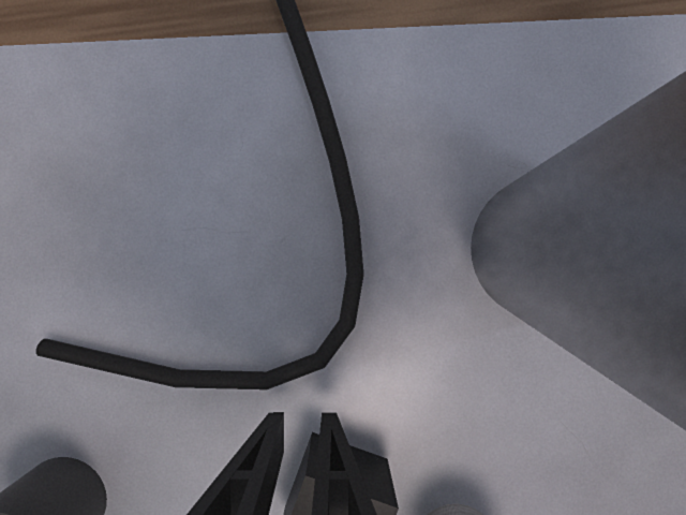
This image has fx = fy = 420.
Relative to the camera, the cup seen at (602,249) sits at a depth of 2.2 inches.
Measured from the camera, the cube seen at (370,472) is 5 inches away.
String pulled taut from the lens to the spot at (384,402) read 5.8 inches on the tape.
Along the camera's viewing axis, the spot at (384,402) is 5.8 inches out.
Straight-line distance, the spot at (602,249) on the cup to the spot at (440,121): 3.8 inches.
